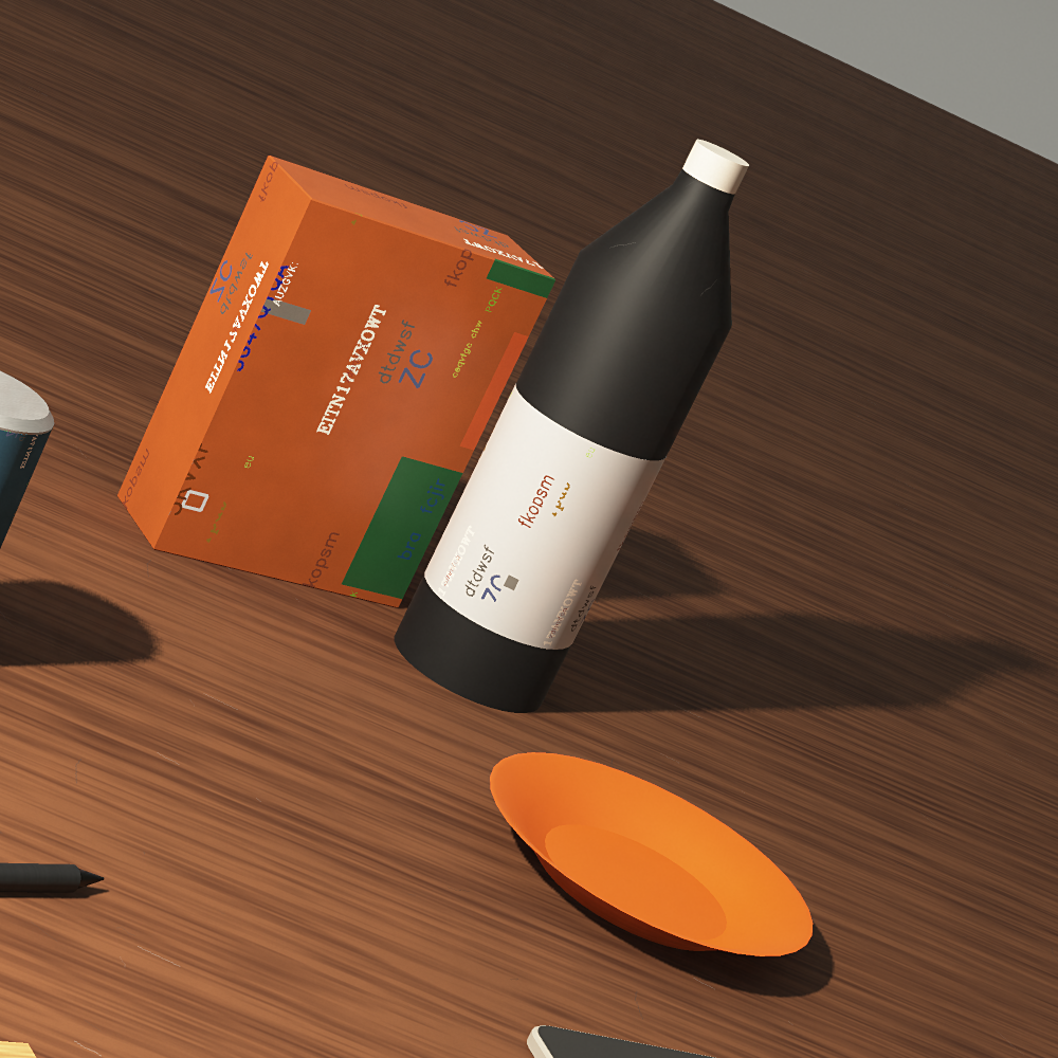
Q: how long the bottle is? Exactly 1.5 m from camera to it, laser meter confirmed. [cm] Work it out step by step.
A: Distance from the camera ~ 150.0 cm, as given
Edges: (453, 692), (725, 149)
Apparent size = sqrt((725 - 453)**2 + (692 - 149)**2) = 607 px
Focal length ~ 2860 px
Real size = distance from the camera * apparent size / focal length = 150.0 * 607 / 2860 = 31.8 cm
